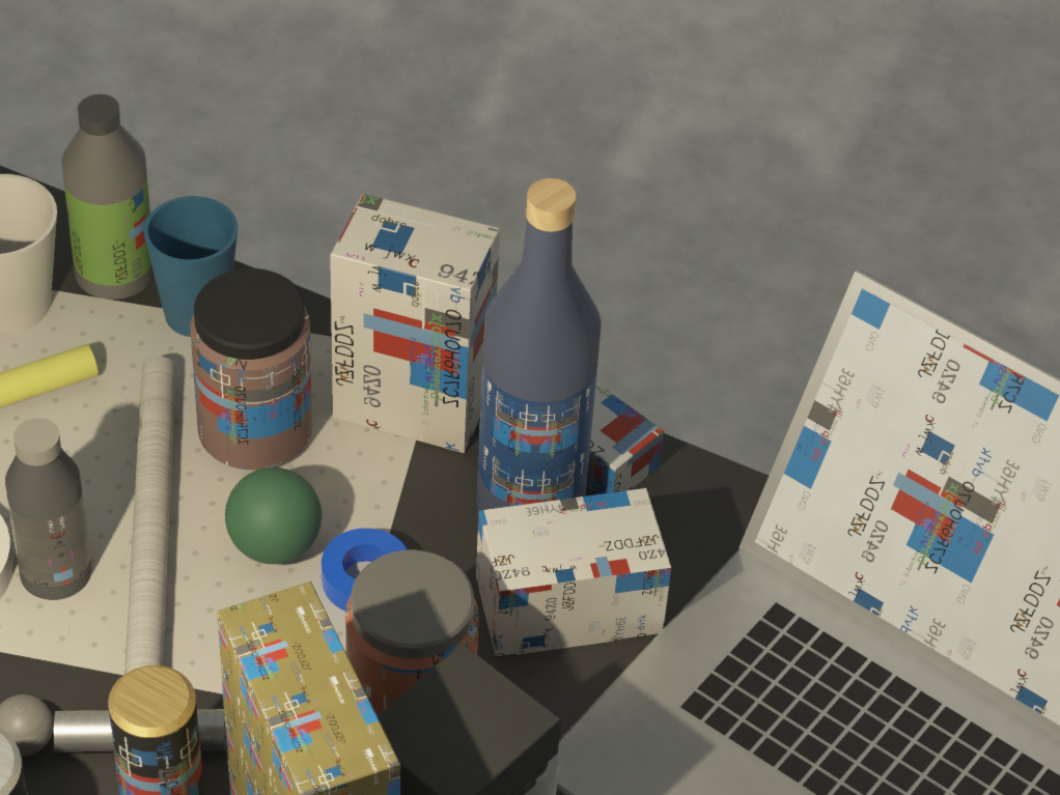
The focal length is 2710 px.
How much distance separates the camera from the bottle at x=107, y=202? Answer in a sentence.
The depth is 6.5 ft.

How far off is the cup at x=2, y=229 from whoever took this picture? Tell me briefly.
Somewhere near 6.7 ft.

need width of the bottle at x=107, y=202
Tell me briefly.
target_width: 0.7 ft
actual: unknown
Close to 0.2 ft.

